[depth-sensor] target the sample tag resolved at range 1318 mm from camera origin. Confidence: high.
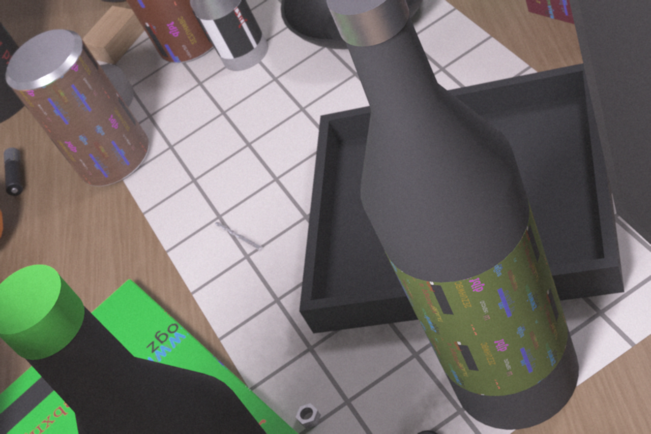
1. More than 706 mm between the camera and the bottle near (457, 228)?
No.
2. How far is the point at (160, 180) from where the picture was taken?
865 mm.
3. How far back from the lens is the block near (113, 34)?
982 mm.
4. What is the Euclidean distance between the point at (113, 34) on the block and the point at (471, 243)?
586 mm.
